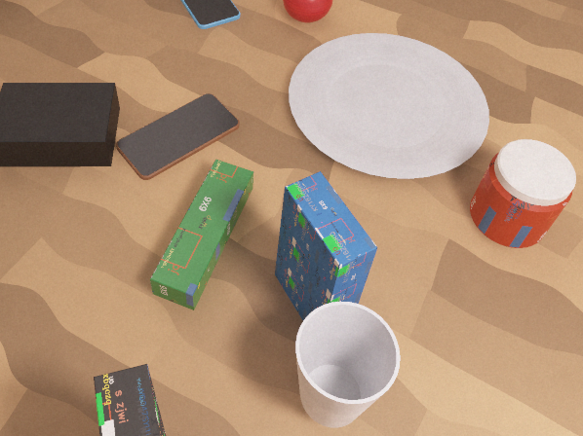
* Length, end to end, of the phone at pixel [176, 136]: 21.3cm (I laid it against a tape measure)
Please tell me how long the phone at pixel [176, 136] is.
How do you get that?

True size ≈ 21.3 cm (as stated)
Answer: 21.3 cm
